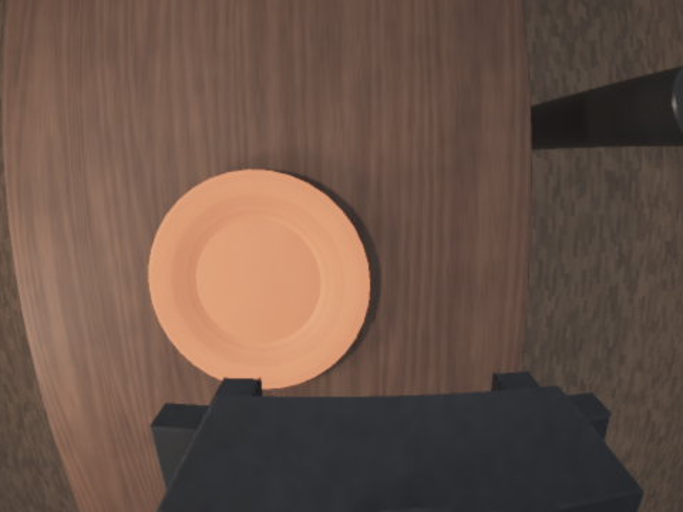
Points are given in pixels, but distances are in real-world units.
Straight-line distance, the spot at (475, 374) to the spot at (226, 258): 27.3 cm.
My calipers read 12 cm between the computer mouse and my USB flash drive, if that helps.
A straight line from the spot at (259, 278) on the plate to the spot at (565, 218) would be 105.9 cm long.
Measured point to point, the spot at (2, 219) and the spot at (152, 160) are 122.4 cm apart.
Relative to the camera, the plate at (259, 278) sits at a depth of 43.9 cm.
